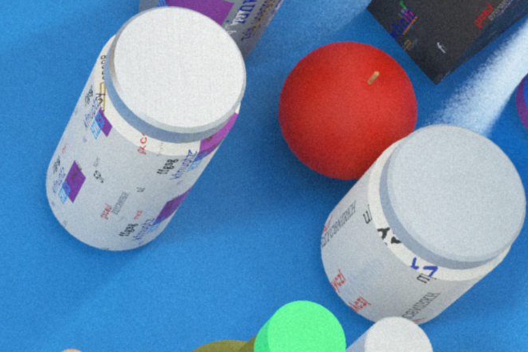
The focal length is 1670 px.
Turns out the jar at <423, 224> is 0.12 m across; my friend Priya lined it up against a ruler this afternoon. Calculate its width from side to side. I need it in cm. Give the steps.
Actual size = 12.0 cm (from the question)
No estimate is needed, so the answer is 12.0 cm.
